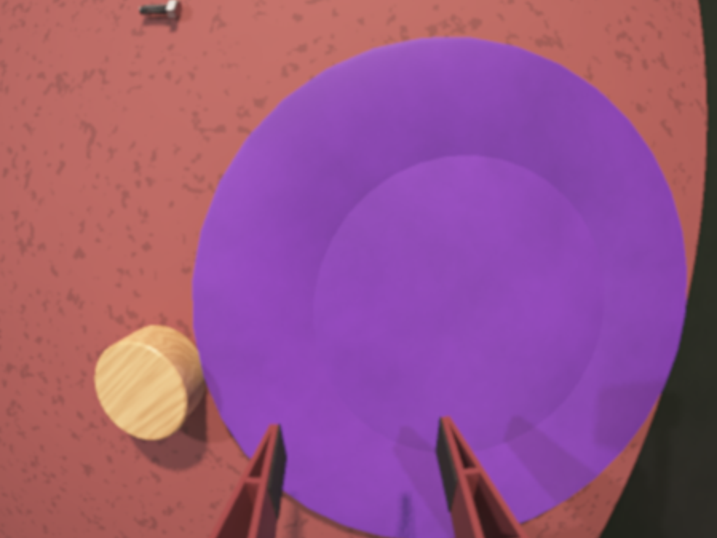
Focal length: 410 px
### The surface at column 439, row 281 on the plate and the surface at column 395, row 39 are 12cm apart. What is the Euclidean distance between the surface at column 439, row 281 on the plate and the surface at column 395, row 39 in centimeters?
12 cm

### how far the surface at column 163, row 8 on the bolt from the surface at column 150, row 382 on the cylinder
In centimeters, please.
18.6 cm

